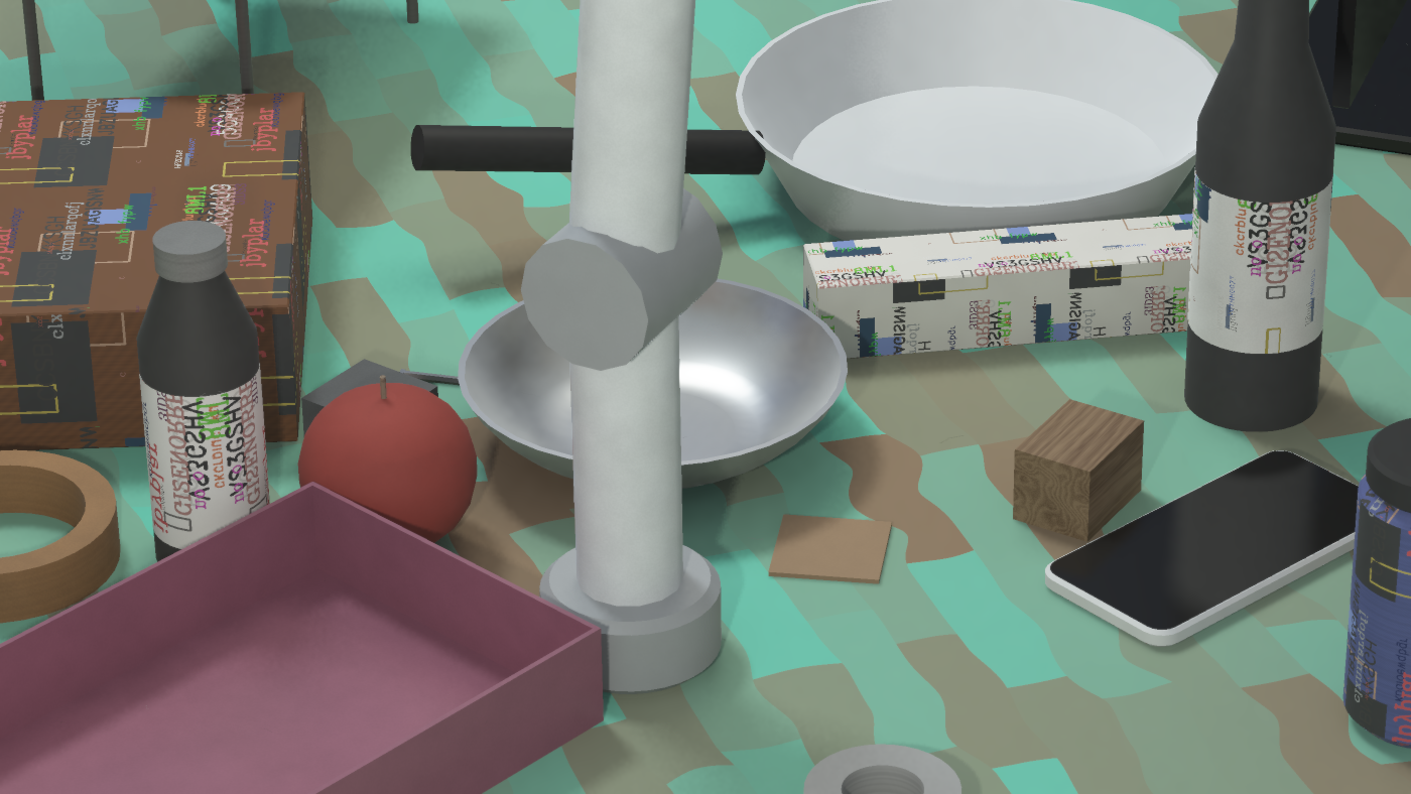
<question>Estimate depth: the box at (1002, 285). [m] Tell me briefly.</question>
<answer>2.01 m or so.</answer>
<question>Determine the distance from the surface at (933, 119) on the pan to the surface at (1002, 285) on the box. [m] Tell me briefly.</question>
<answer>The distance is about 0.23 m.</answer>
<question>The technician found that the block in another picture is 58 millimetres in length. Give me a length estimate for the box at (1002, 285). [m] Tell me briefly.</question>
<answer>Approximately 0.18 m.</answer>
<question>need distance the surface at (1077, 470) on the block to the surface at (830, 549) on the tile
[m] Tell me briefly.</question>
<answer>I'd say 0.11 m.</answer>
